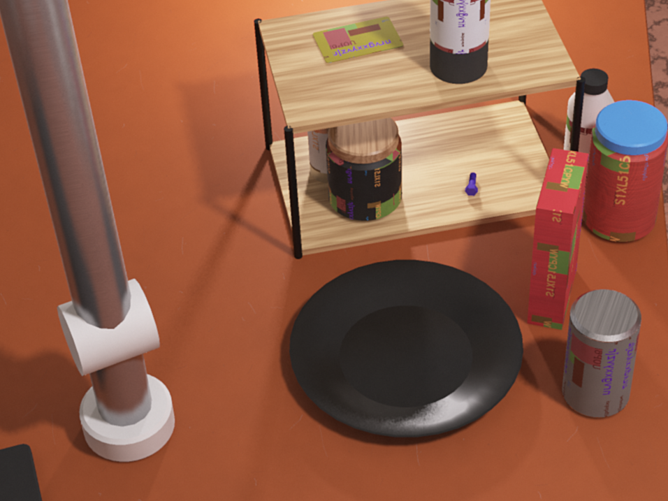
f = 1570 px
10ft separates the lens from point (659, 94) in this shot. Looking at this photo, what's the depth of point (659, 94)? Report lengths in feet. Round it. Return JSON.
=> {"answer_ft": 10}
